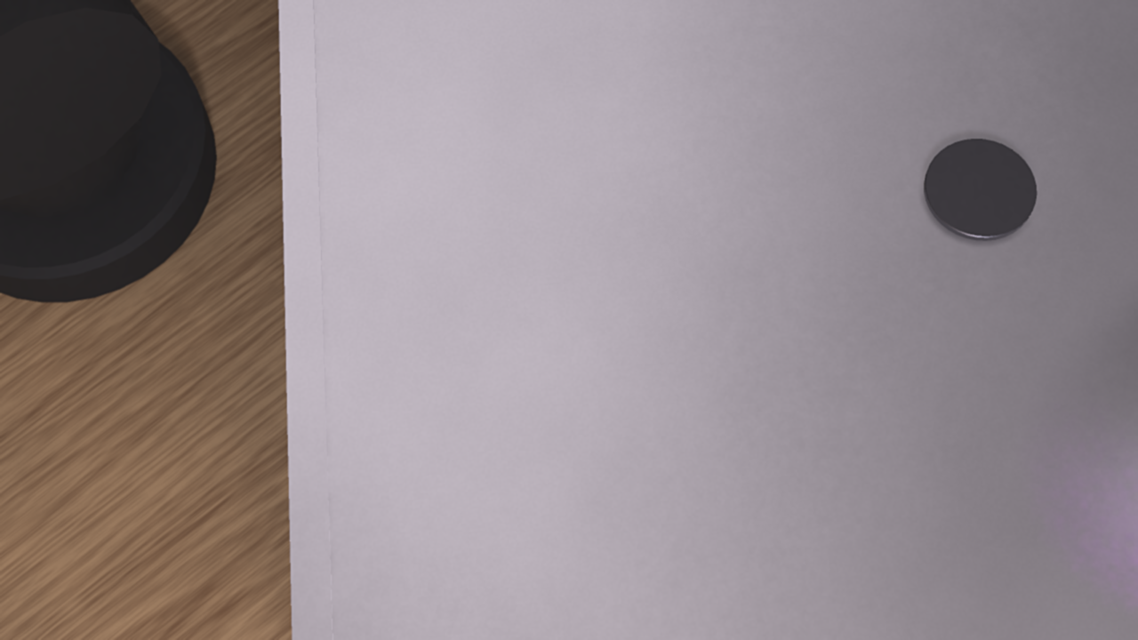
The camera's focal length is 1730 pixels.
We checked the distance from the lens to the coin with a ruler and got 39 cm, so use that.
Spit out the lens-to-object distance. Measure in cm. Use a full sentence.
Measured from the camera, the coin is 39 cm away.

